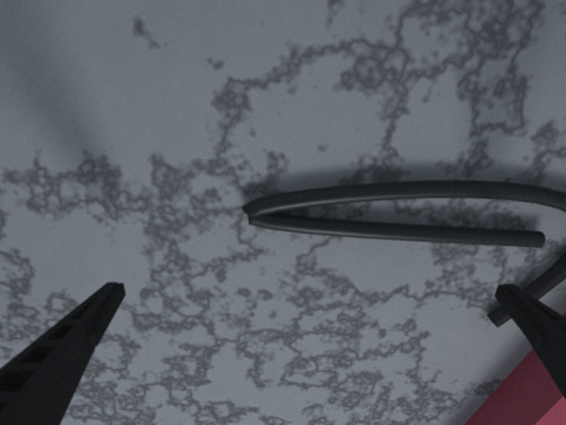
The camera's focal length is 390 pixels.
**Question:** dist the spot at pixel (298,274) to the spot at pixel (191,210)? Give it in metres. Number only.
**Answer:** 0.043

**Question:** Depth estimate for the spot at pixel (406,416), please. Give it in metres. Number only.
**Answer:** 0.17

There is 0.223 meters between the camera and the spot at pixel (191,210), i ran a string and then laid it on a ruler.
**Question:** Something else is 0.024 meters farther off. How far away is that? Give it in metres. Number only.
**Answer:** 0.247

